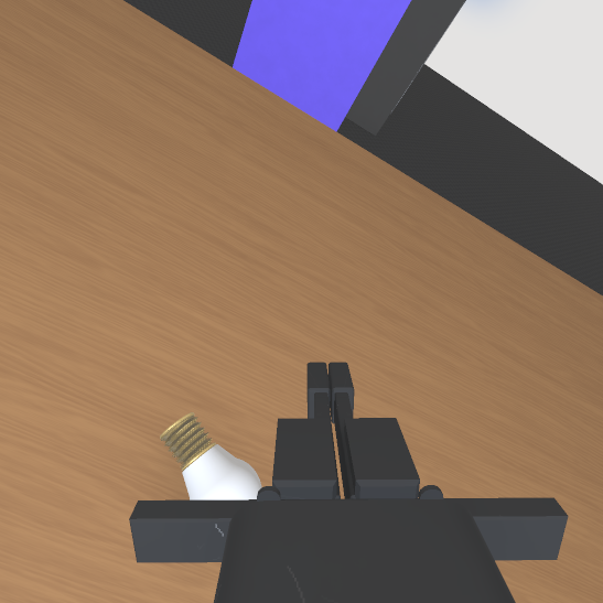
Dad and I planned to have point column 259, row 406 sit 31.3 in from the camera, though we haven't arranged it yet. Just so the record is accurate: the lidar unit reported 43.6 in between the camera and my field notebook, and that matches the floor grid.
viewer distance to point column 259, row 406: 12.1 in
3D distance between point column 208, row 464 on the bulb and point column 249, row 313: 5.7 in
